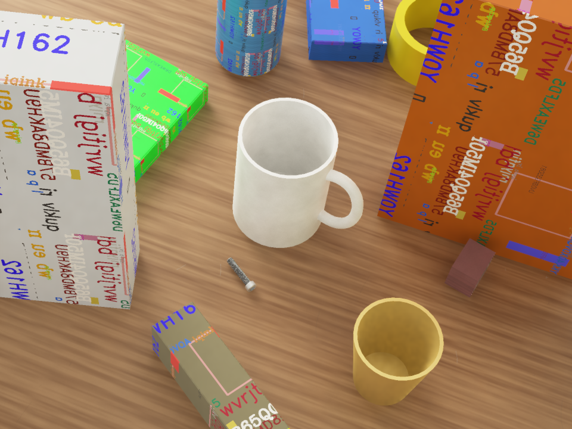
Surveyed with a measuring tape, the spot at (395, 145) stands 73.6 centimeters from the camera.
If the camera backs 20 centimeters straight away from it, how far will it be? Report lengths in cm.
93.6 centimeters
